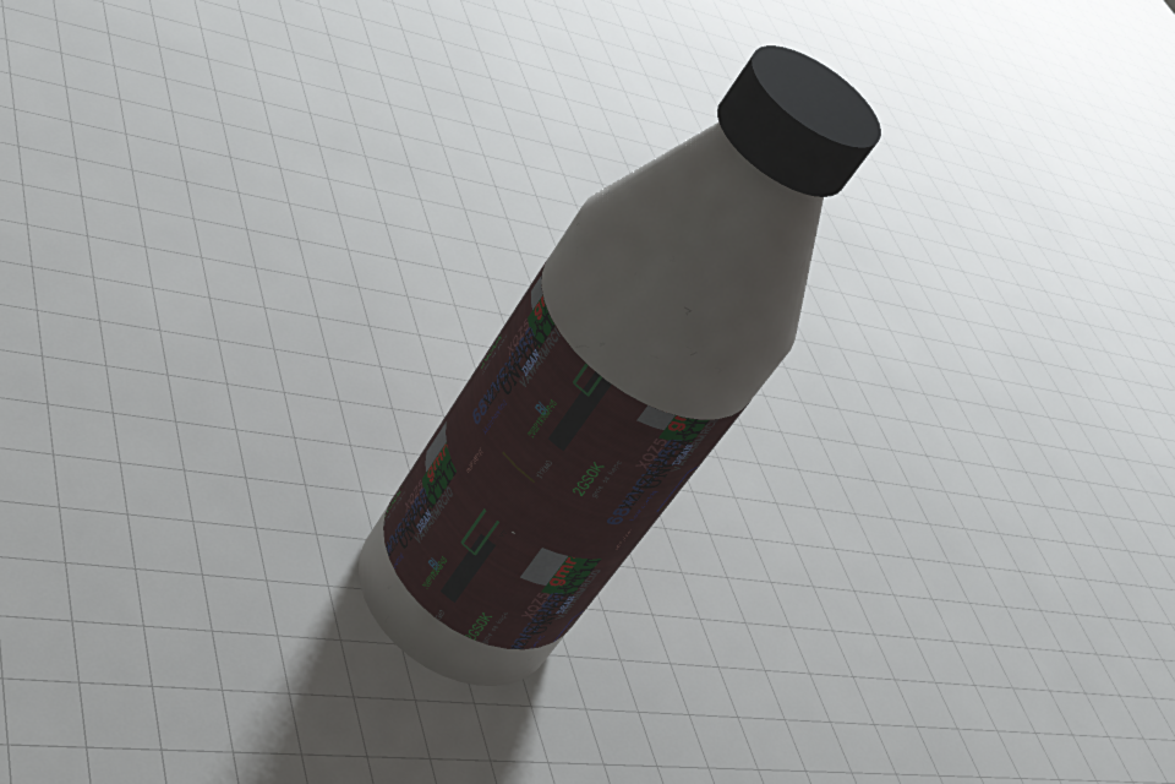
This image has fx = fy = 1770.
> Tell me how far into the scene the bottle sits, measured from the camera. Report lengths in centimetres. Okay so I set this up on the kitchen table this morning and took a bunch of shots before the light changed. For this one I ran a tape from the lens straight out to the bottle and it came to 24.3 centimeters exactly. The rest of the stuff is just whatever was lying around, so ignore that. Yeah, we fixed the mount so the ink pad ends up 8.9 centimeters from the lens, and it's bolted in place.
24.3 centimeters
